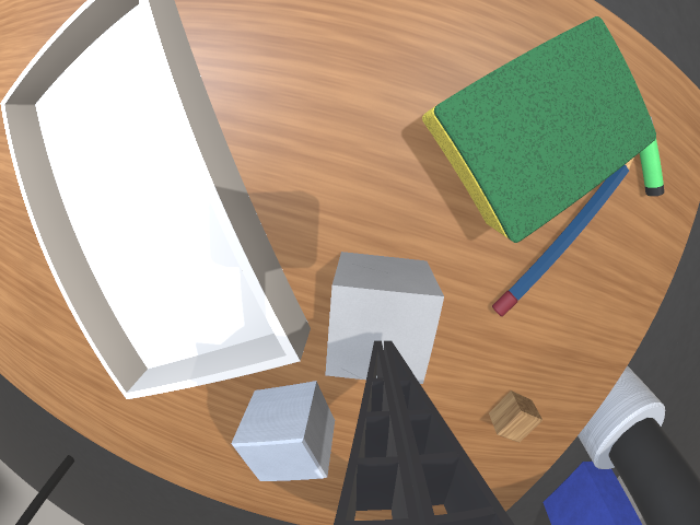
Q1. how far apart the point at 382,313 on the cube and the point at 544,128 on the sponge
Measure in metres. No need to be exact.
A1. 0.11 m.

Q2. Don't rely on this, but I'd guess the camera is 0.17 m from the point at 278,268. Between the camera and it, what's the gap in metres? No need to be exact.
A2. 0.18 m.

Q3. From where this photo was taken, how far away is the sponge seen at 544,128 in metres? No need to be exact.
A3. 0.12 m.

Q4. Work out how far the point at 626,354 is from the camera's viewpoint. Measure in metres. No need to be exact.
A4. 0.2 m.

